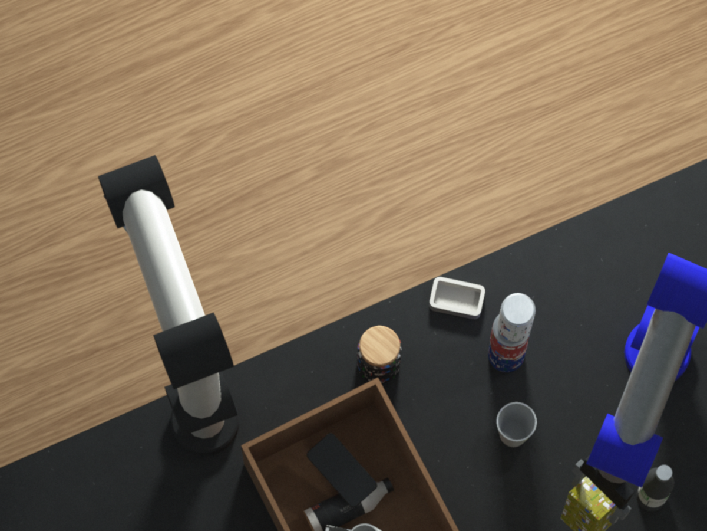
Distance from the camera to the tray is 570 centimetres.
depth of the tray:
570 centimetres
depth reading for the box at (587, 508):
534 centimetres
